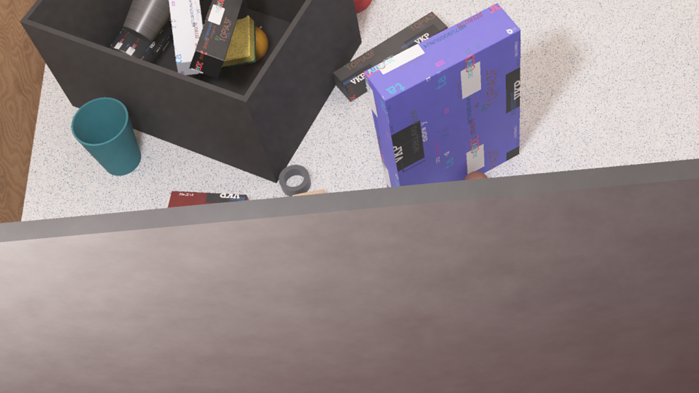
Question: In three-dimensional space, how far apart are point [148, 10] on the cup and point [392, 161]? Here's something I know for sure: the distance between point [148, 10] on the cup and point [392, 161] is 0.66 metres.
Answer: 0.66 metres

